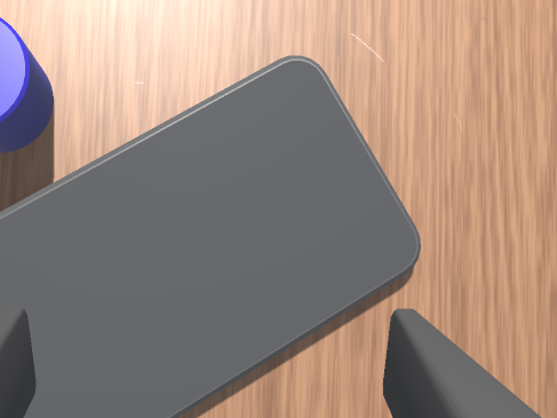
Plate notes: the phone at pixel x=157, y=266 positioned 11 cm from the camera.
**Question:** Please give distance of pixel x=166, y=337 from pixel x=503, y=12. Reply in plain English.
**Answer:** I get 10.8 cm.

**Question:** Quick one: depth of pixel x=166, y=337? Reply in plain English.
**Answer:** That's 11 cm.

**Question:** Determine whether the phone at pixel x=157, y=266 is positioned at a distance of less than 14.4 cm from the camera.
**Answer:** yes

